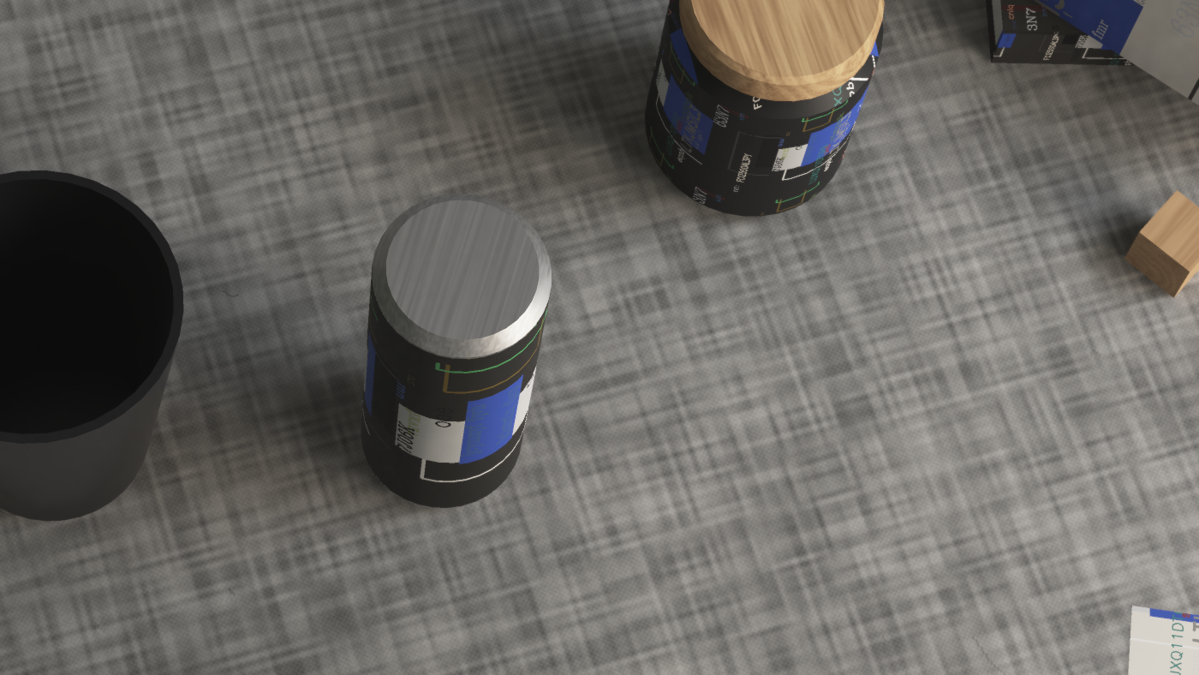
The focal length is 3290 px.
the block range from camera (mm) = 1114
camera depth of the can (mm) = 955
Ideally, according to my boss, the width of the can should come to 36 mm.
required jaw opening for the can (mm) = 52
